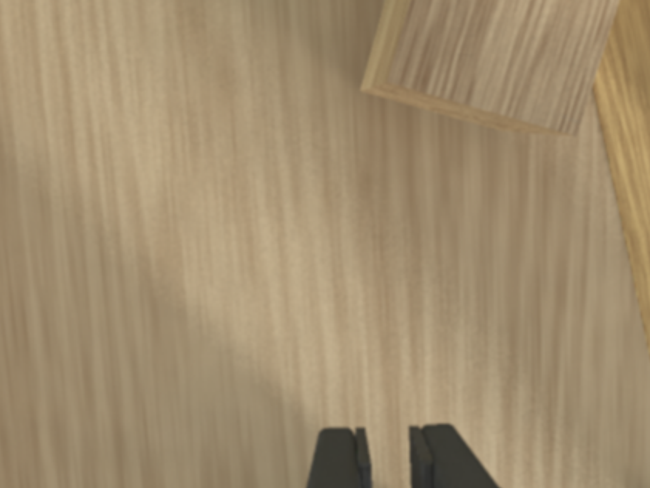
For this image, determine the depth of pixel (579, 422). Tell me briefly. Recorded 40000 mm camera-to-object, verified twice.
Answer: That 40000 mm doesn't fit this picture. I'd estimate 213 mm.
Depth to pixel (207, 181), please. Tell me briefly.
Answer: Its depth is about 191 mm.
